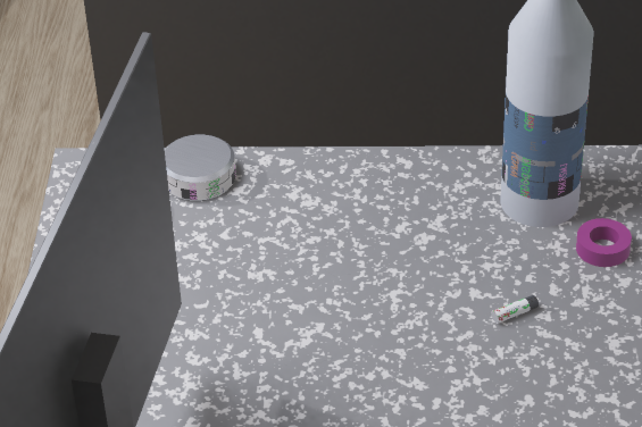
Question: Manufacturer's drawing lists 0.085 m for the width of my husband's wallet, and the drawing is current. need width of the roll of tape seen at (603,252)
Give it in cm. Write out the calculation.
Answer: Depth ~ 194.5 cm
Opposite edges: (576, 242), (630, 242)
Apparent size = 630 - 576 = 54 px
Focal length ~ 1800 px
True size = depth * apparent size / focal length = 194.5 * 54 / 1800 = 5.8 cm
